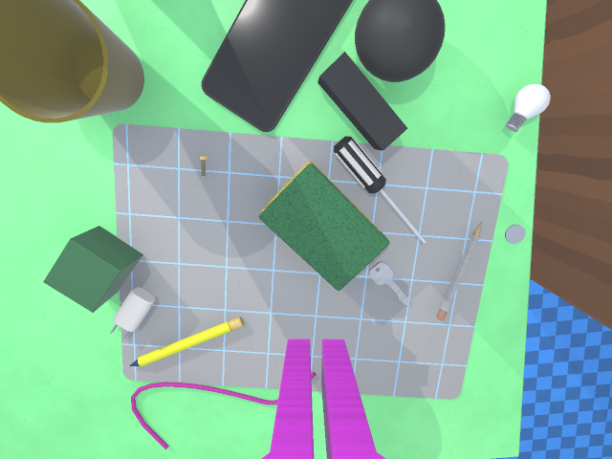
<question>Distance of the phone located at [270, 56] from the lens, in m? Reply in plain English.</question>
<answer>The camera is separated from the phone located at [270, 56] by 0.312 m.</answer>
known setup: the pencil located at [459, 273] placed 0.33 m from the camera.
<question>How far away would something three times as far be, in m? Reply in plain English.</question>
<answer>Going by the figure you gave, it's 0.99 m.</answer>
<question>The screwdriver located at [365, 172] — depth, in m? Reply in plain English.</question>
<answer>The range from the camera to the screwdriver located at [365, 172] is 0.296 m.</answer>
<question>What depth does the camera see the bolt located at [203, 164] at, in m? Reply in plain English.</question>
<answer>The bolt located at [203, 164] has a depth from the camera of 0.307 m.</answer>
